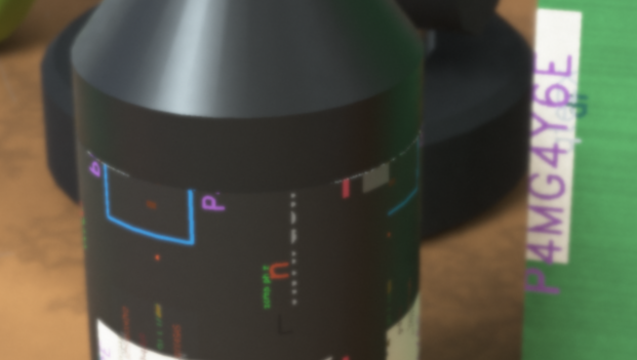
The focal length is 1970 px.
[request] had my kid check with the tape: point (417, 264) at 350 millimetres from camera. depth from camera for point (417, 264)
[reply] 350 millimetres
